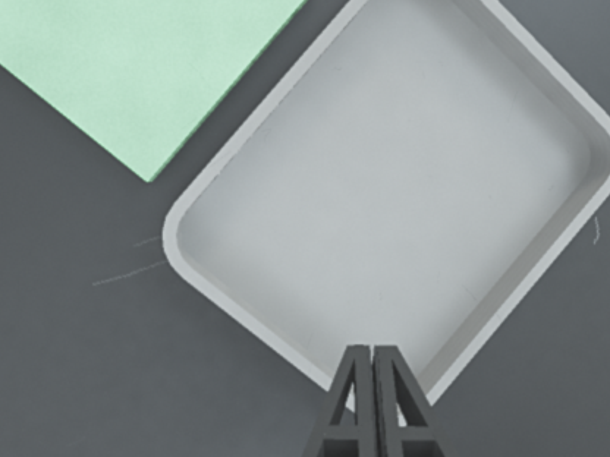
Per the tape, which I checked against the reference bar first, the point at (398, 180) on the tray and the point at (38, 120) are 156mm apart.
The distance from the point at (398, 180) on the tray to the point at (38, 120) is 156mm.
